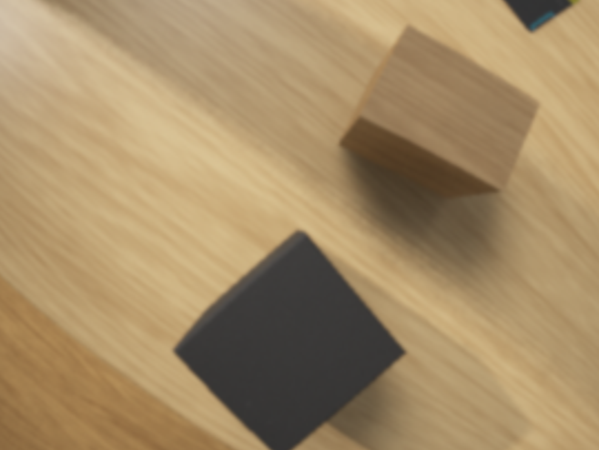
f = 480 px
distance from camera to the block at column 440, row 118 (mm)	173
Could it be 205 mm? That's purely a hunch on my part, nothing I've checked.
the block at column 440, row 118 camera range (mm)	173
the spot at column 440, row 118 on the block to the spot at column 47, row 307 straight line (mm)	213
